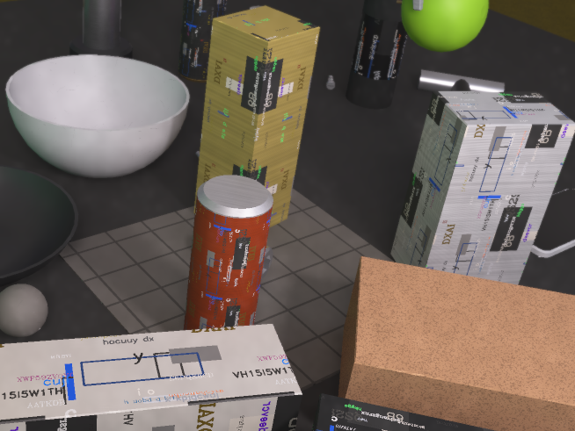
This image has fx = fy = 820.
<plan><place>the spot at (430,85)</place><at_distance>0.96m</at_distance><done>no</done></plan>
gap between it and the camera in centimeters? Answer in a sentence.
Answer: The distance between the lens and the spot at (430,85) is 110.8 cm.
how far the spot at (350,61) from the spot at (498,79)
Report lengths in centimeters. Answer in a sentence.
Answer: A string stretched from the spot at (350,61) to the spot at (498,79) would measure 21.3 cm.
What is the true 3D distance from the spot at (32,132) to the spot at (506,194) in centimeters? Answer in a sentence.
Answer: Going straight from the spot at (32,132) to the spot at (506,194) covers 42.3 cm.
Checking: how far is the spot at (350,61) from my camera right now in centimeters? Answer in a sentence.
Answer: The depth of the spot at (350,61) is 117.8 cm.
